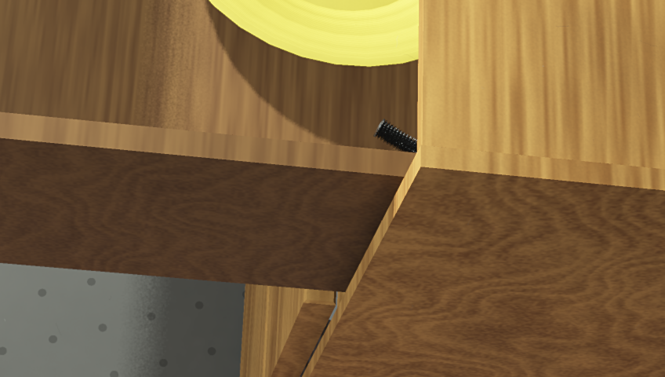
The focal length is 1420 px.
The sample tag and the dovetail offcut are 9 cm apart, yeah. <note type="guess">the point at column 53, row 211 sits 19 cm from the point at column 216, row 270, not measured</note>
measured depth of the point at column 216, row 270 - 49.1 cm
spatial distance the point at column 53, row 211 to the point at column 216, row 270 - 6.8 cm
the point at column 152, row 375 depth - 77 cm
